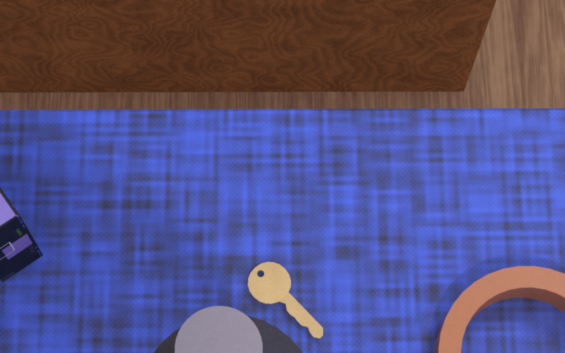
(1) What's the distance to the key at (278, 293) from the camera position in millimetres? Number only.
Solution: 795
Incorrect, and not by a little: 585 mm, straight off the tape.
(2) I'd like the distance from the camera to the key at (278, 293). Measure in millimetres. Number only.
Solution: 585
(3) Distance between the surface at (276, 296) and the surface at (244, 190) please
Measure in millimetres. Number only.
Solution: 48
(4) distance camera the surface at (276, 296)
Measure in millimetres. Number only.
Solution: 585
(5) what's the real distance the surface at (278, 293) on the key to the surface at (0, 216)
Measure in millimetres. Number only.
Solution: 121
